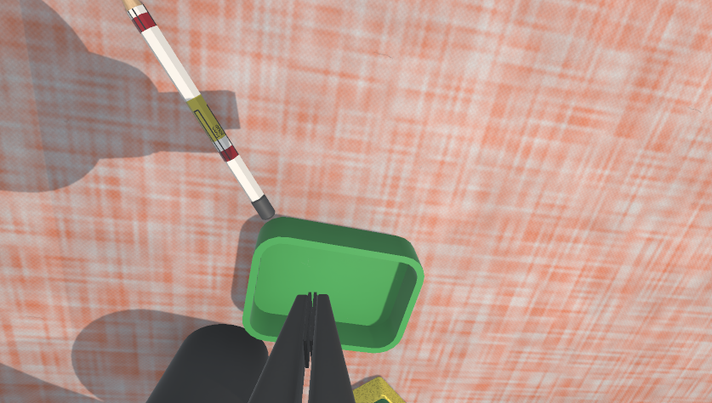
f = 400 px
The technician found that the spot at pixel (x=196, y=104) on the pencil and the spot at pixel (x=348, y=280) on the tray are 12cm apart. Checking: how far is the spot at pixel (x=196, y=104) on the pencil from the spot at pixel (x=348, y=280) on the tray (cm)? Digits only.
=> 12
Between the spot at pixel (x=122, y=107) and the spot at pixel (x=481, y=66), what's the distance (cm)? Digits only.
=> 16
